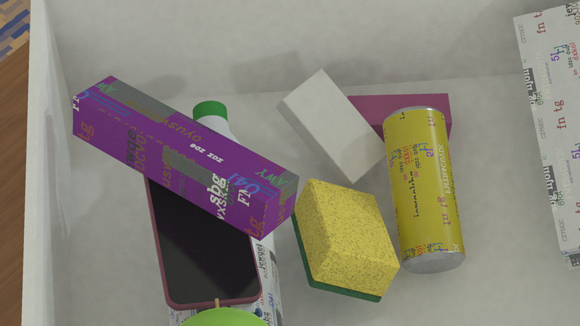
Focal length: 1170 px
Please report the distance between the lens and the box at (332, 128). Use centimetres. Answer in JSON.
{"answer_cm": 100.5}
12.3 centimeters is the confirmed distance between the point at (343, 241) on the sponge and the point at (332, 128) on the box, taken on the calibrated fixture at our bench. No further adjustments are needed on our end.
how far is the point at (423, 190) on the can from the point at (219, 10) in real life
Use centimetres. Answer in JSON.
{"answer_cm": 21.6}
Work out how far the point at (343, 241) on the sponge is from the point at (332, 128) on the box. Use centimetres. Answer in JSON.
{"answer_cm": 12.3}
